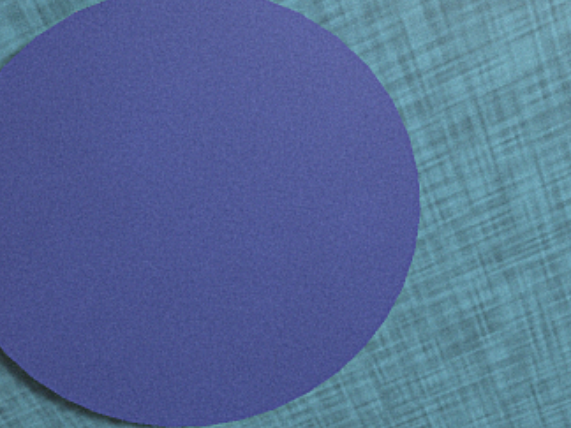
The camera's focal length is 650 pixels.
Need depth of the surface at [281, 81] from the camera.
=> ~133 millimetres
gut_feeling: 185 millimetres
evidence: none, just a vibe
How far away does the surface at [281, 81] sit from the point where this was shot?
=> ~133 millimetres
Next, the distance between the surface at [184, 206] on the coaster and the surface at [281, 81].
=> ~33 millimetres
